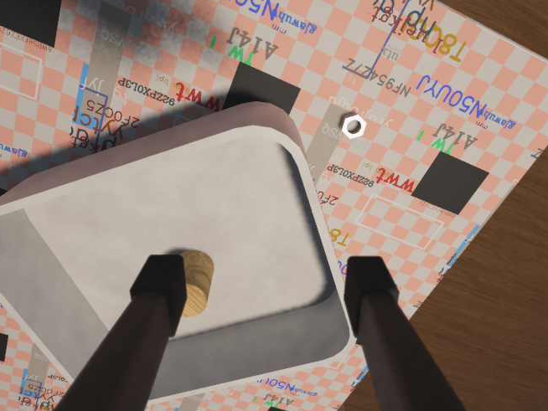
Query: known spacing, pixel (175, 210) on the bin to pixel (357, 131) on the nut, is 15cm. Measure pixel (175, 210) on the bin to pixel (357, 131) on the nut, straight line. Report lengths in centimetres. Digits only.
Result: 15
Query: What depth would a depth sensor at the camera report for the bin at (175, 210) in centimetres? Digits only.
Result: 29.2
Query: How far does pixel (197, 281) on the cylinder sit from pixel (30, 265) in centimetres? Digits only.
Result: 12.9
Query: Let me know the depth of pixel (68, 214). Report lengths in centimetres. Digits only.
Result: 29.2
